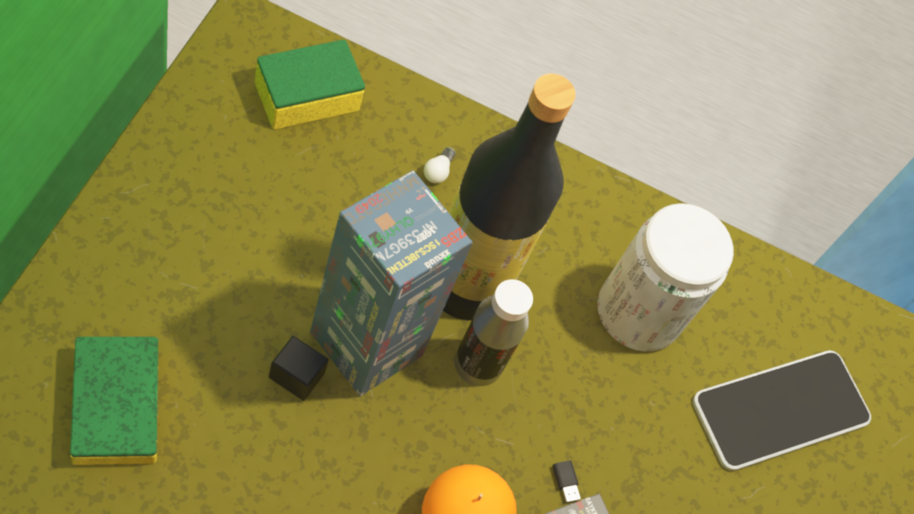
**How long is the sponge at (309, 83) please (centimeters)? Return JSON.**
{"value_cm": 9.3}

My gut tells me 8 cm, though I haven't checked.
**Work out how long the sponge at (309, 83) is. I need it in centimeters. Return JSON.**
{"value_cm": 9.3}

